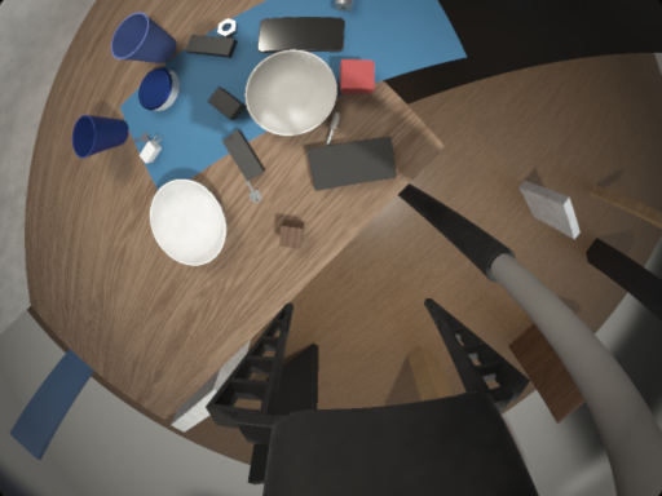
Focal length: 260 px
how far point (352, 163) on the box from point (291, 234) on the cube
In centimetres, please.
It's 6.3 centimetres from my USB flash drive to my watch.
16.2 centimetres.
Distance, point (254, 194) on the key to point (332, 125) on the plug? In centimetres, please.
18.8 centimetres.
